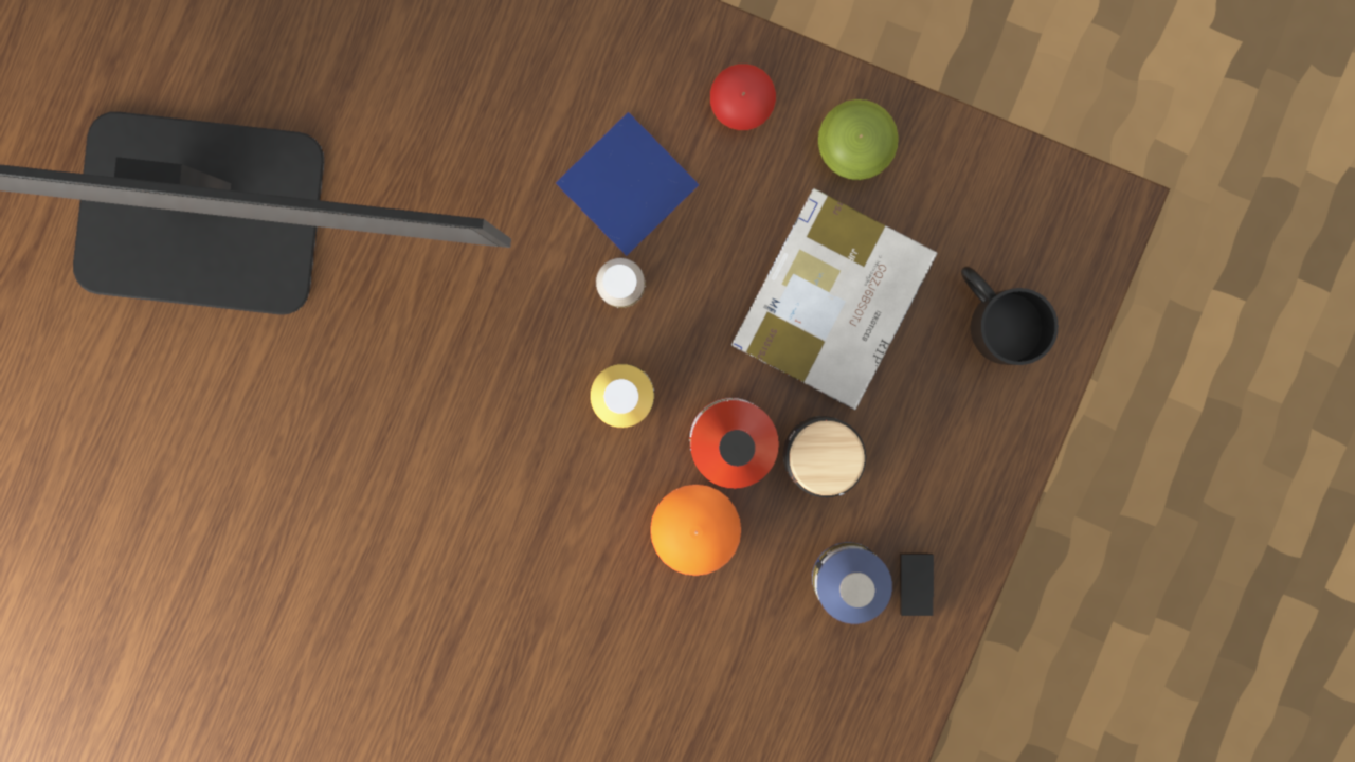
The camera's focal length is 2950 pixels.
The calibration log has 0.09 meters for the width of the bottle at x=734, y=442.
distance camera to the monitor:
3.29 meters
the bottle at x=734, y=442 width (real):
0.09 meters
